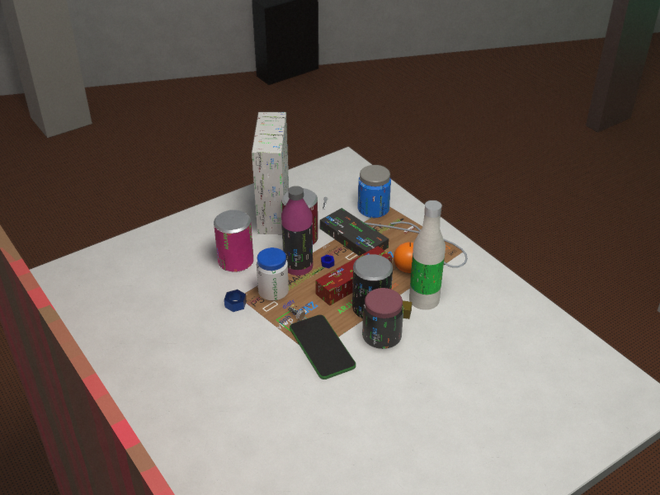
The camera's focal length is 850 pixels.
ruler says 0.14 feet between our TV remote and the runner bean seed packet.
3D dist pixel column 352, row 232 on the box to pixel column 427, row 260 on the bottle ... 0.9 feet.
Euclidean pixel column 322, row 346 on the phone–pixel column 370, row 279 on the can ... 0.5 feet.
